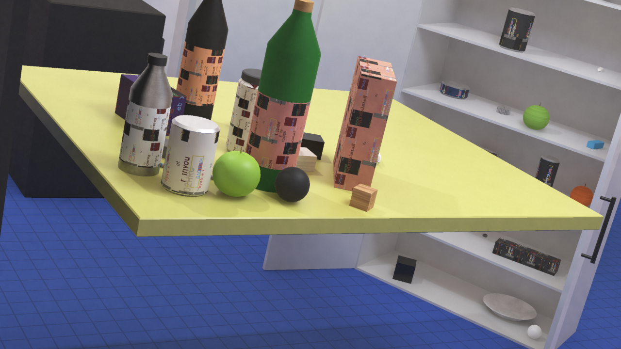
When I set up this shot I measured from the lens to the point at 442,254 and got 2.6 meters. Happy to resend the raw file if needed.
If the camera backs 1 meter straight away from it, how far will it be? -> 3.6 meters
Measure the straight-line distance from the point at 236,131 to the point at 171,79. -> roughly 0.4 meters
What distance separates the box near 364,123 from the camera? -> roughly 1.4 meters
